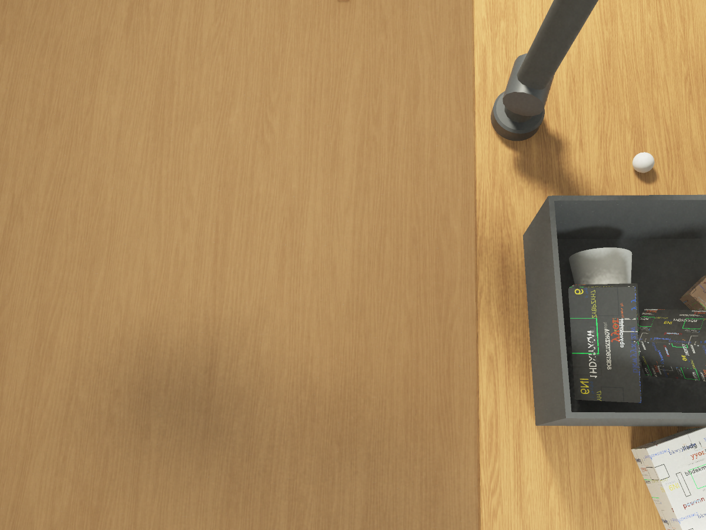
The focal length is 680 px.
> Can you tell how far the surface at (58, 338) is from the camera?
1.913 metres
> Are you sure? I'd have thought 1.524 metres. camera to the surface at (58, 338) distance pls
1.913 metres
